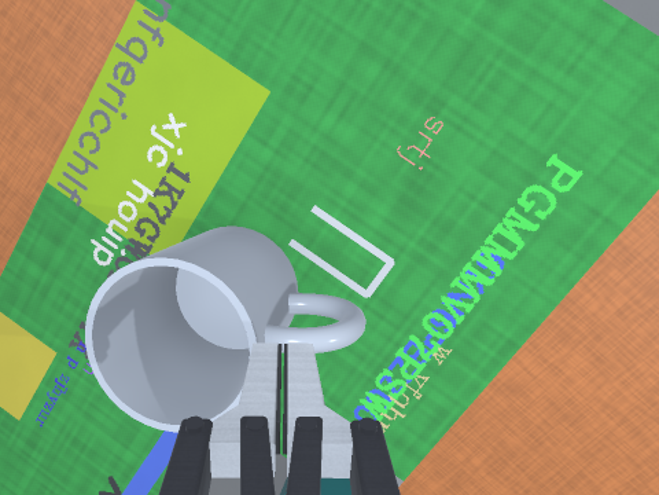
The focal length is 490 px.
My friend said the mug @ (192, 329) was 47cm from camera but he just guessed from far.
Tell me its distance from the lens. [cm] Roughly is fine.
26cm from the camera.
